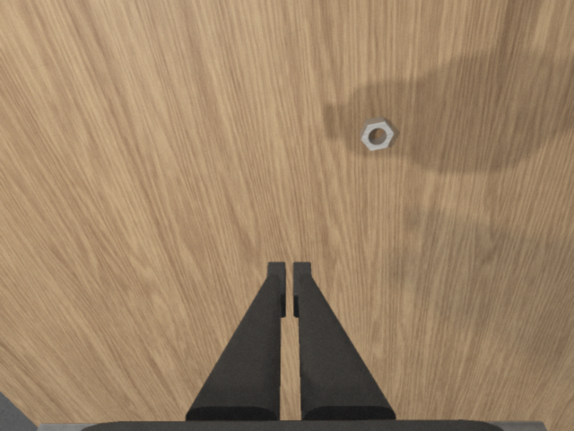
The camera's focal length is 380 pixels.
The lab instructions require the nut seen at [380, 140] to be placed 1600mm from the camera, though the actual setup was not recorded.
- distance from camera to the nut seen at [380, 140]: 267mm
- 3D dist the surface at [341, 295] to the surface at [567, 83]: 240mm
